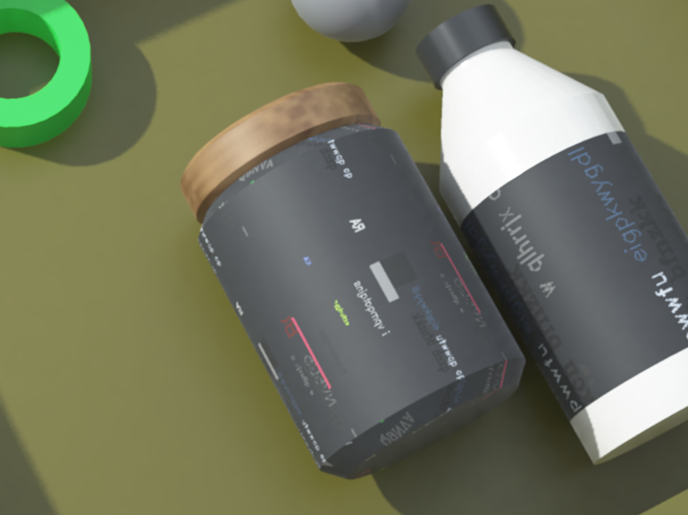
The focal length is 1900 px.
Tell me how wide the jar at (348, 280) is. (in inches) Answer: About 2.7 in.
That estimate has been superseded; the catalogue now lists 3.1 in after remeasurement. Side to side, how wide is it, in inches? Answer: 3.1 in.
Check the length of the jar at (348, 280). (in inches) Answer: About 5.2 in.
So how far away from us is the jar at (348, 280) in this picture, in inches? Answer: About 24.8 in.
